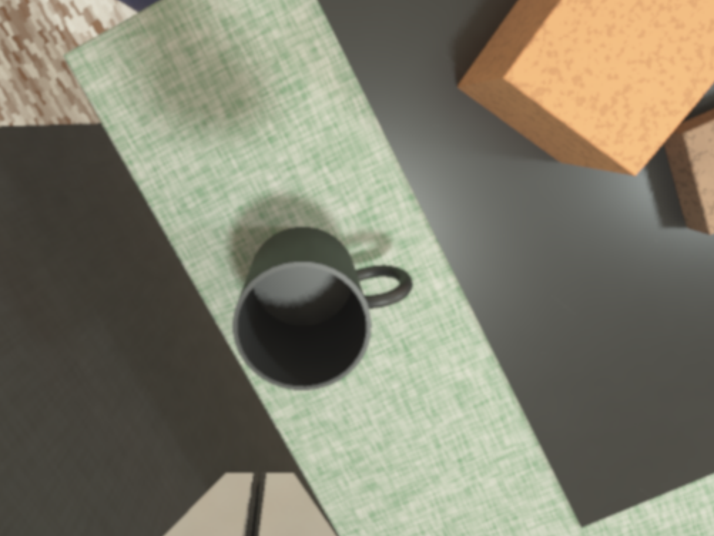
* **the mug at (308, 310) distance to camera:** 40.9 cm
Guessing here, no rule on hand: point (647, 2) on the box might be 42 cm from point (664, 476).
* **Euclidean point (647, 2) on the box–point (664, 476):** 42.6 cm
